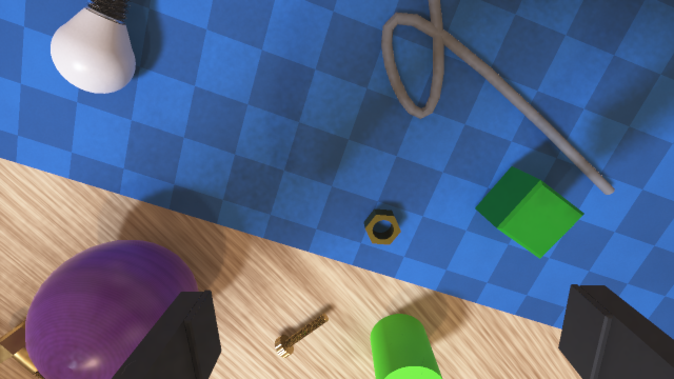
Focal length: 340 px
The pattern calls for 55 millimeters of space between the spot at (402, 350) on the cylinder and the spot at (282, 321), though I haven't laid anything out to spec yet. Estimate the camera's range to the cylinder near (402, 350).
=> Approx. 171 millimeters
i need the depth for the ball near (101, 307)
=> Approx. 127 millimeters
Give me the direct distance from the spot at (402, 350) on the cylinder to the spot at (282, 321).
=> Approx. 71 millimeters
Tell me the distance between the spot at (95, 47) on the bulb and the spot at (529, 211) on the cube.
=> Approx. 188 millimeters
